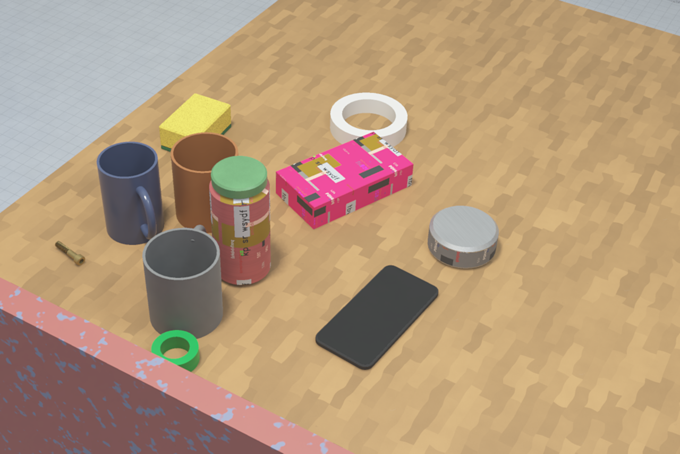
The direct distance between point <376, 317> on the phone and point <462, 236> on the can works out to 15.6 centimeters.
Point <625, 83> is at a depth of 159.3 centimeters.
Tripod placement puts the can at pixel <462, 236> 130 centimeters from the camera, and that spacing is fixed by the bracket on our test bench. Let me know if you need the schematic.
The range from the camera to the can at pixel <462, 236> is 130 centimeters.
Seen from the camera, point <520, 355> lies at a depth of 120.4 centimeters.
